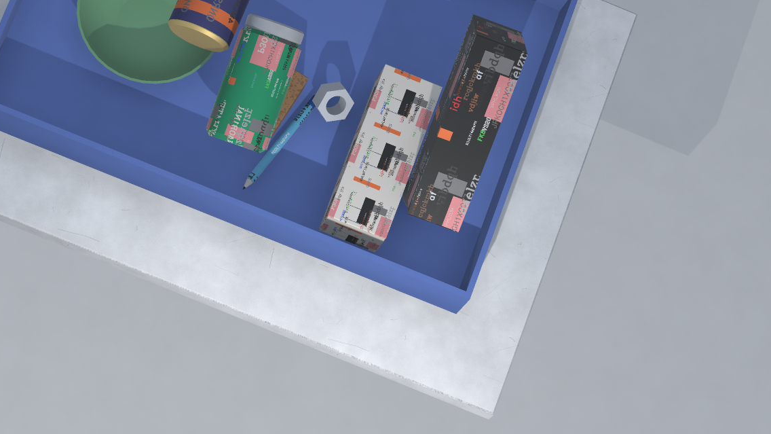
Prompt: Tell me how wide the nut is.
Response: 0.04 metres

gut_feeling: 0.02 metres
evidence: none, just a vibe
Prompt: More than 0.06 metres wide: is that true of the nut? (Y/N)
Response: N

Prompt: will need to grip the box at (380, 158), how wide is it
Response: 0.07 metres

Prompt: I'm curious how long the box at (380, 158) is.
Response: 0.2 metres

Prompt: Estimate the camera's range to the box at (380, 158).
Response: 3.1 metres

